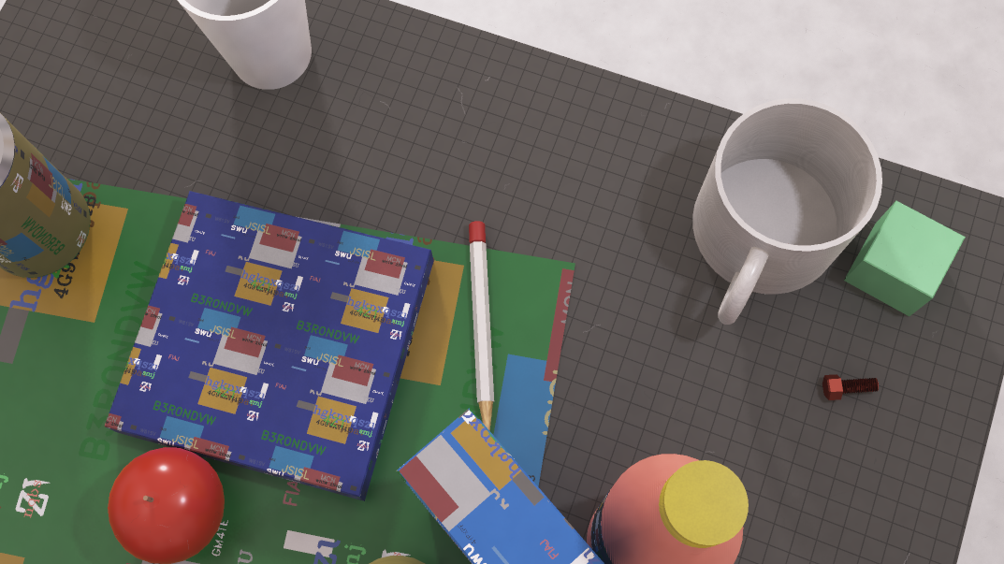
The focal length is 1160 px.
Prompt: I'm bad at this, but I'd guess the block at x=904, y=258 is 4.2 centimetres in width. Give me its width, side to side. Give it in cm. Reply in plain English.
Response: It measures about 4.4 centimetres.

